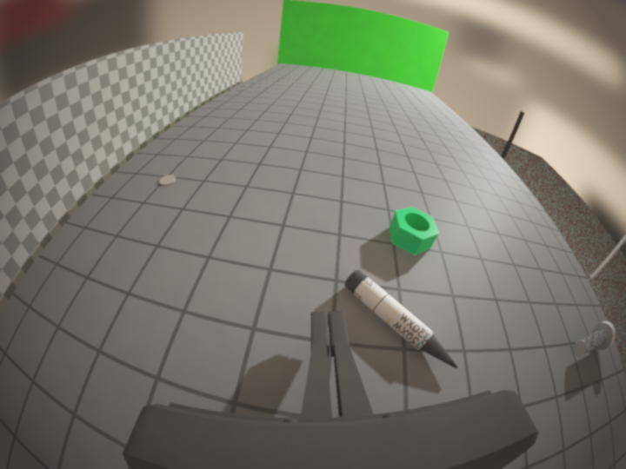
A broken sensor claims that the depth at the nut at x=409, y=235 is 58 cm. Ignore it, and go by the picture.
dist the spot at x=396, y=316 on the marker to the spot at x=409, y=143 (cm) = 34.5
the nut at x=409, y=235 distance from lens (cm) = 21
